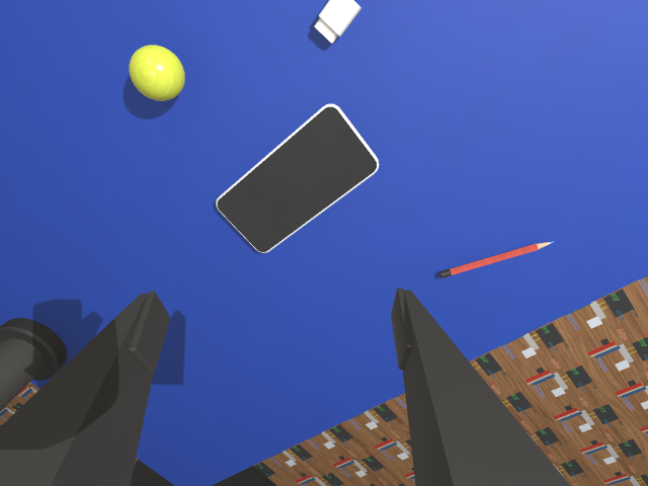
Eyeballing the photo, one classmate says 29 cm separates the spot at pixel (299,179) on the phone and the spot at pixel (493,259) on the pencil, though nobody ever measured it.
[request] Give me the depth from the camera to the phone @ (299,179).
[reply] Roughly 35.5 cm.
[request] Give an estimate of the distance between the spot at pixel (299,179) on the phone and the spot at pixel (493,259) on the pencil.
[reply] Roughly 20.9 cm.
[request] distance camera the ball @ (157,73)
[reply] Roughly 29.5 cm.
